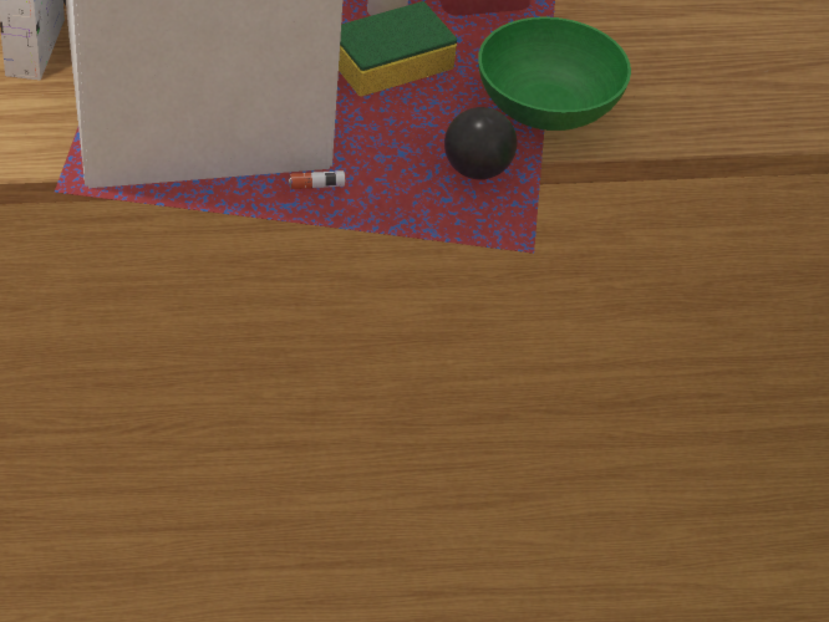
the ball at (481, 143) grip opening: 0.06 m
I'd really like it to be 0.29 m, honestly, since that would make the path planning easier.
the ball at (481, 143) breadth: 0.06 m
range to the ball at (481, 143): 1.64 m
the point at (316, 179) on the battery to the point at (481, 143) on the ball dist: 0.15 m
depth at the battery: 1.66 m
